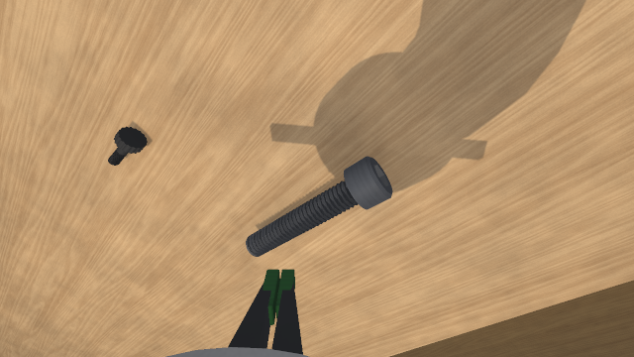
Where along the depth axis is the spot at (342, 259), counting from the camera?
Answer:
The depth is 22.9 cm.
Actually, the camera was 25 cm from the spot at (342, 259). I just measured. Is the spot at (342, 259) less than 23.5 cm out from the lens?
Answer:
no
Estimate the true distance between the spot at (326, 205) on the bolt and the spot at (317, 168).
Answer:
Straight line: 3.3 cm.
